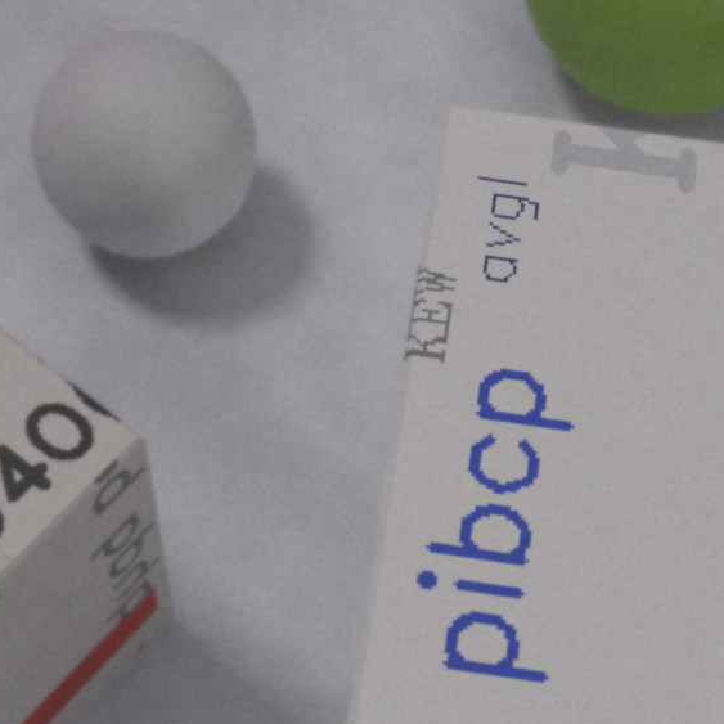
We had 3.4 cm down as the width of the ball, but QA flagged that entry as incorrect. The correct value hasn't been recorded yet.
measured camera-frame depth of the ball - 34 cm
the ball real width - 4.6 cm
